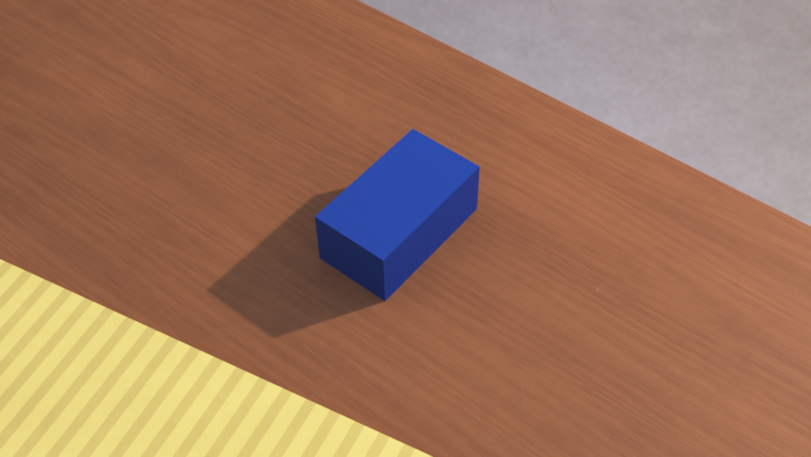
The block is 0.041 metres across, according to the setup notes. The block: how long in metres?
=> 0.065
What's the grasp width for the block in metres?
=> 0.041
